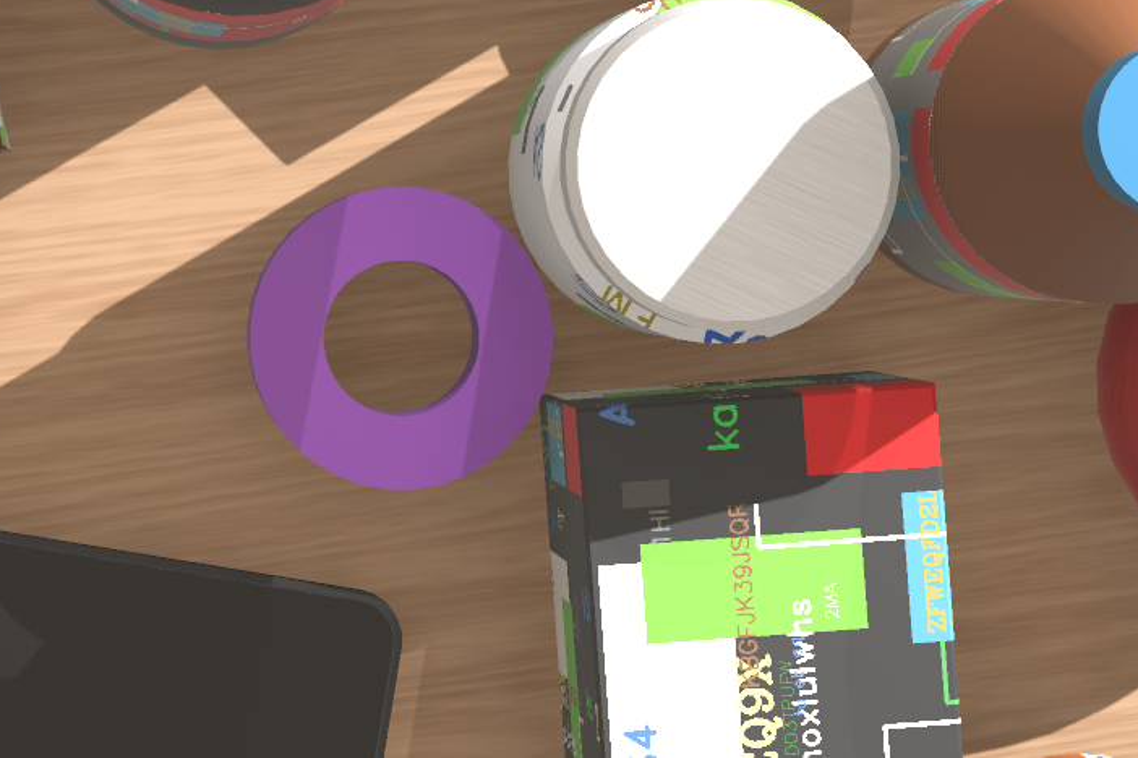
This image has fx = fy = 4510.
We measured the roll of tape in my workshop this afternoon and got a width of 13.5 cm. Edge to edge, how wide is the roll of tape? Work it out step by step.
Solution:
Real span = 13.5 cm (from the question)
So the width is 13.5 cm.
